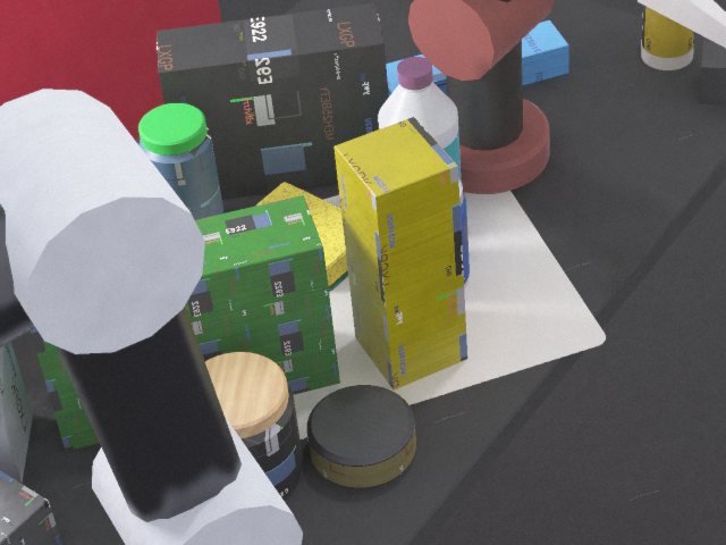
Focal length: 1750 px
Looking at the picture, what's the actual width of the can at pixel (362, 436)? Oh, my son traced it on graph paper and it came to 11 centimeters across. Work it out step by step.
Real size = 11.0 cm (from the question)
There's nothing to calculate: the width is 11.0 cm.
